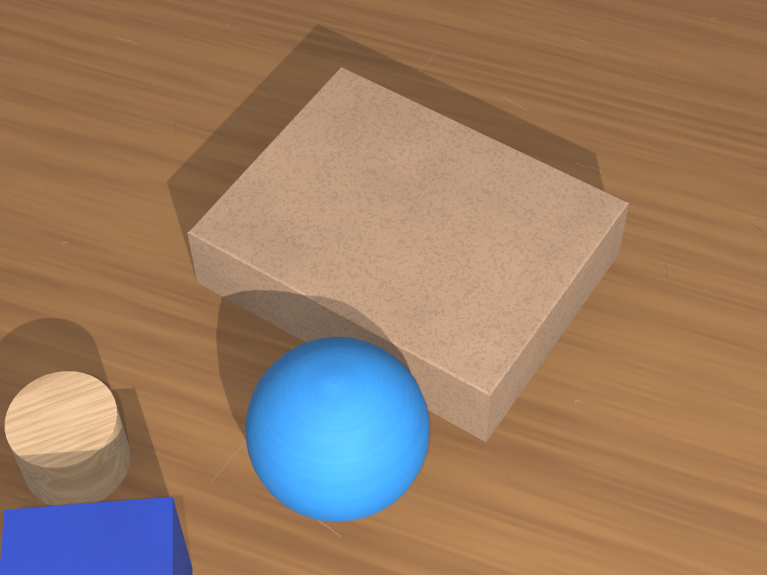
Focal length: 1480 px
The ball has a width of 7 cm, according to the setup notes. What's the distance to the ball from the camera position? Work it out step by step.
True size ≈ 7.0 cm (as stated)
Endpoints: (246, 429), (428, 429)
Size in pixels = 428 - 246 = 182 px
Distance = focal length * true size / size in pixels = 1480 * 7.0 / 182 = 56.9 cm
